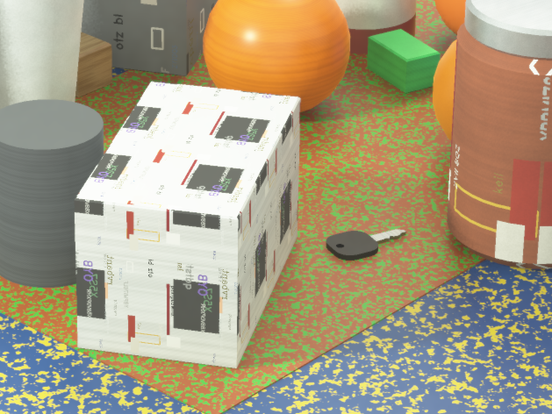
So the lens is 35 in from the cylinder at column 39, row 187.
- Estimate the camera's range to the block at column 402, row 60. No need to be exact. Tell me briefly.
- The block at column 402, row 60 has a depth from the camera of 42 in.
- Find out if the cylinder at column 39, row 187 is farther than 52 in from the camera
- no
